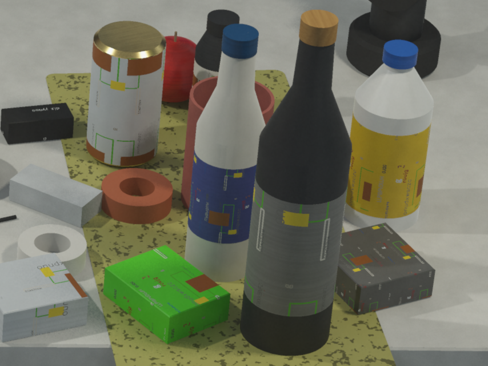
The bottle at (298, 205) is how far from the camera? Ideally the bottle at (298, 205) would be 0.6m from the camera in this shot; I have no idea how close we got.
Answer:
2.4m
